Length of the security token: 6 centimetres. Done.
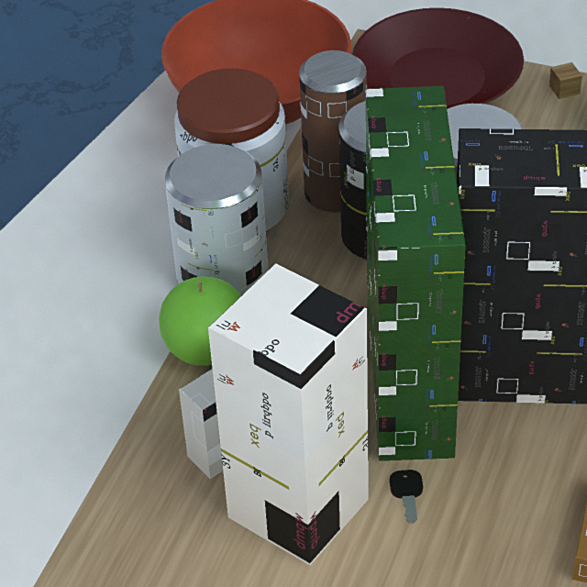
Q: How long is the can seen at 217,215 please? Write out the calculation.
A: Depth ~ 129.1 cm
Endpoints: (211, 144), (220, 278)
Apparent size = sqrt((220 - 211)**2 + (278 - 144)**2) = 134 px
Focal length ~ 1670 px
True size = depth * apparent size / focal length = 129.1 * 134 / 1670 = 10.4 cm
